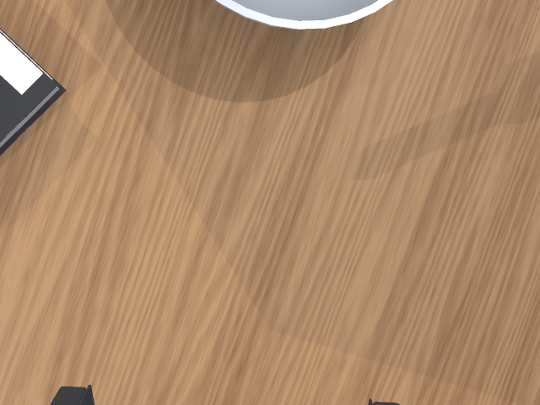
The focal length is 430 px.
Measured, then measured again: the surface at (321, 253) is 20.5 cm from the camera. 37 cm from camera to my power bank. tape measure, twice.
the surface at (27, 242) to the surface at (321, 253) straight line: 13.3 cm
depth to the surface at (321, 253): 20.5 cm
